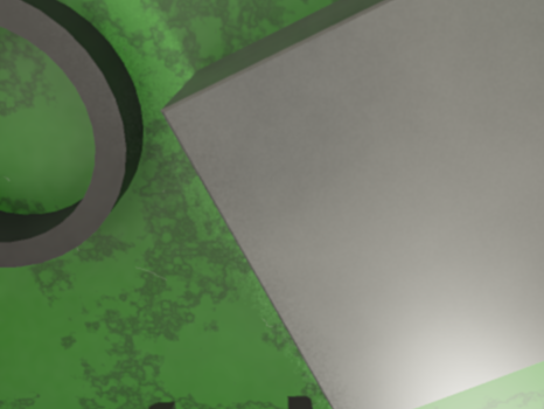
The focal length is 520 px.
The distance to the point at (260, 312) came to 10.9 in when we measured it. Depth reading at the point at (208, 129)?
6.1 in

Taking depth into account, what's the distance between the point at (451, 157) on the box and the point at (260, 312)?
6 in

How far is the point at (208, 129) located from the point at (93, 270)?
5.7 in

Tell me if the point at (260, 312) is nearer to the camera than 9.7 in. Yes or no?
no

